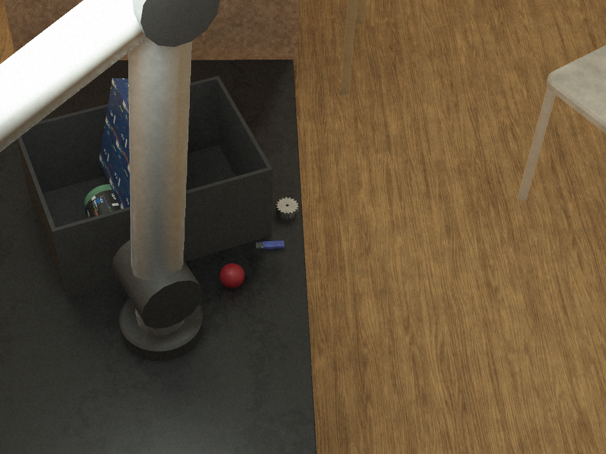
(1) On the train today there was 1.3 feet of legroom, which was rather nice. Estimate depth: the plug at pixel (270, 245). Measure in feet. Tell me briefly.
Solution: The camera is 6.2 feet from the plug at pixel (270, 245).
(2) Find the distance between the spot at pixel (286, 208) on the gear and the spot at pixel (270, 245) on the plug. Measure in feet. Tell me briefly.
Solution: They're about 0.3 feet apart.
